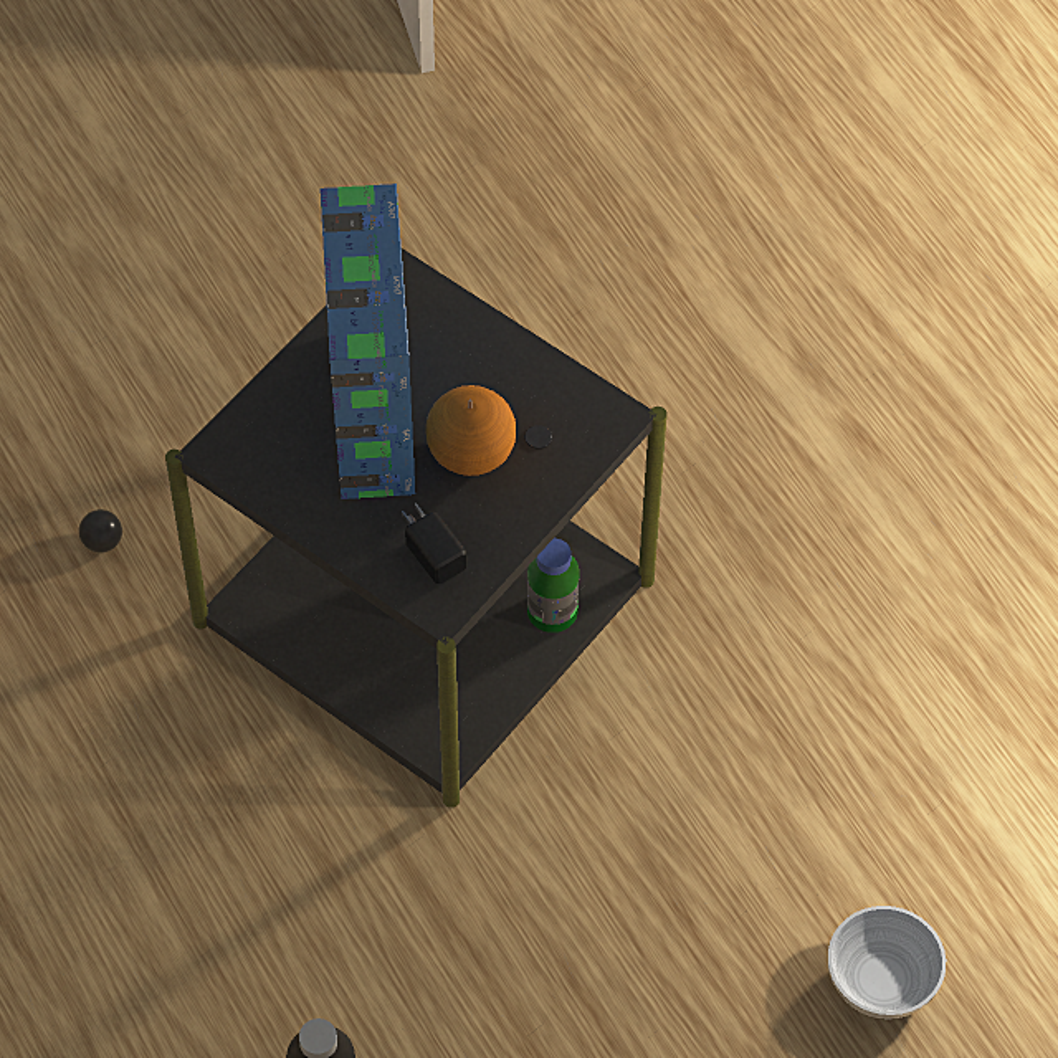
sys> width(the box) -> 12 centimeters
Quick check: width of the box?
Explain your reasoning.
Actual span ≈ 12.0 cm (as stated)
There's nothing to calculate: the width is 12.0 cm.
